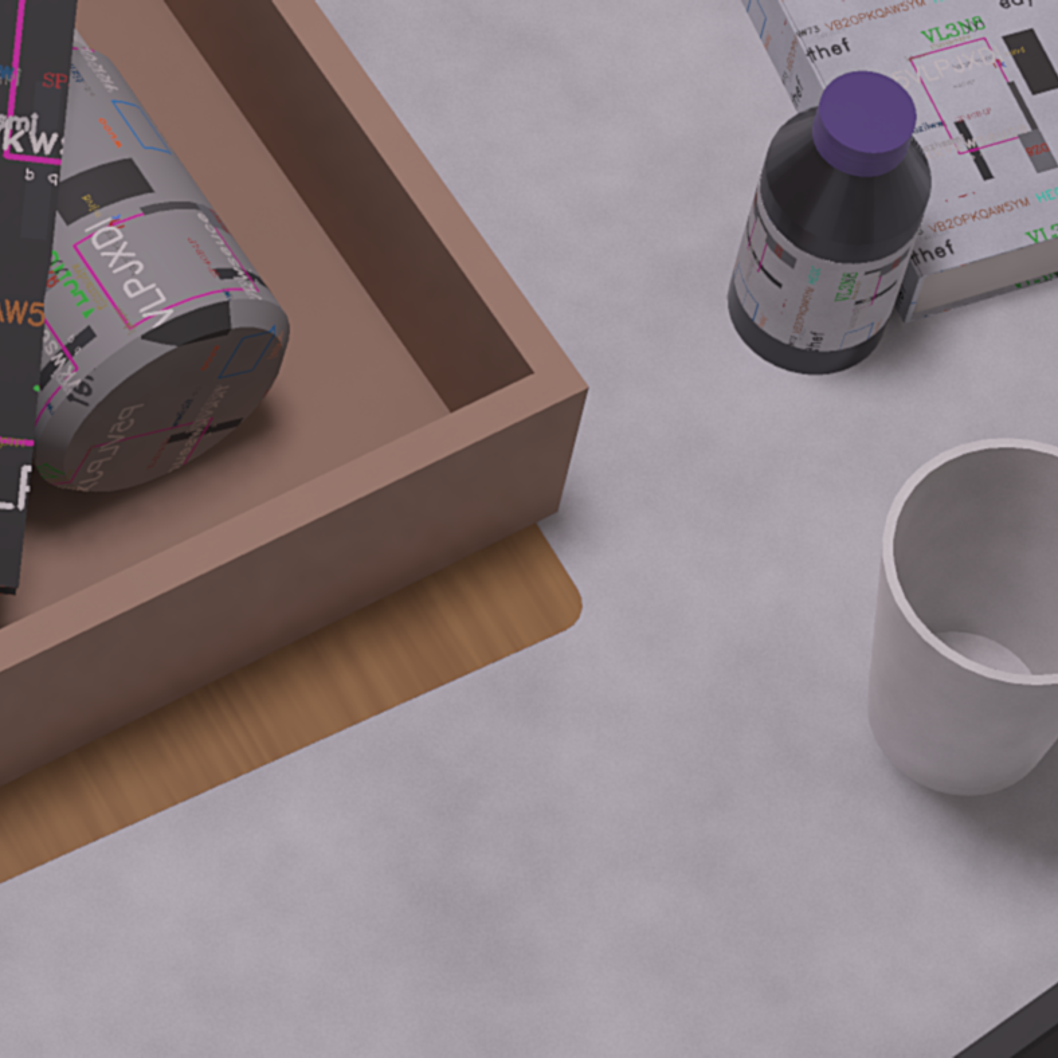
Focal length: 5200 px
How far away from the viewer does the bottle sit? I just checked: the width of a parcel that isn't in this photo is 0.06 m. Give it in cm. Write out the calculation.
True size: about 5.1 cm
Edges: (754, 197), (913, 247)
Apparent size = sqrt((913 - 754)^2 + (247 - 197)^2) = 167 px
Depth = focal length * true size / apparent size = 5200 * 5.1 / 167 = 158.8 cm
